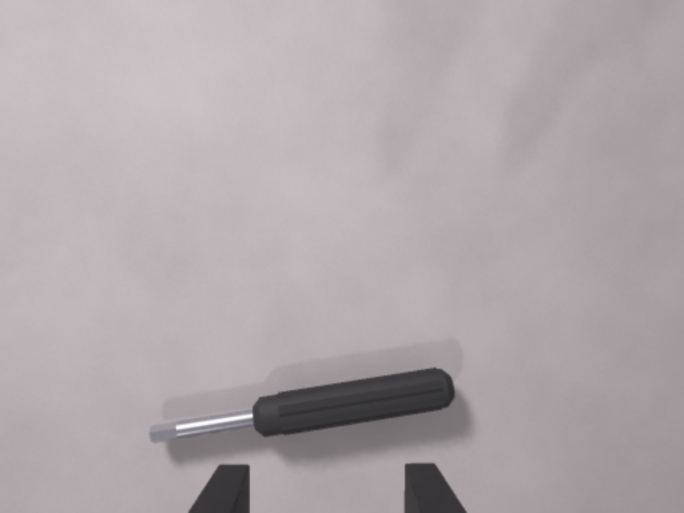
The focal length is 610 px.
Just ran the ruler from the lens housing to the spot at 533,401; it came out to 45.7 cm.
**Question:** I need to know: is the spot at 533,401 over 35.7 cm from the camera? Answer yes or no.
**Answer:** Yes.

